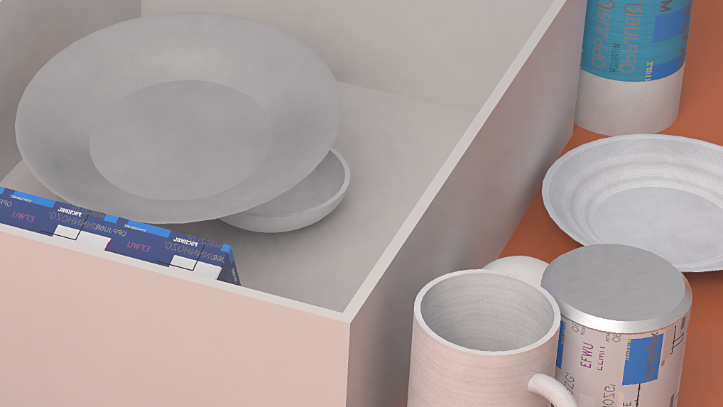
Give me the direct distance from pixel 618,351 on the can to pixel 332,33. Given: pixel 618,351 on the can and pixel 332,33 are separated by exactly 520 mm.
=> 520 mm
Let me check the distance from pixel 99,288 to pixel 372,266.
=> approximately 289 mm
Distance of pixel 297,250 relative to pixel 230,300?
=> approximately 286 mm
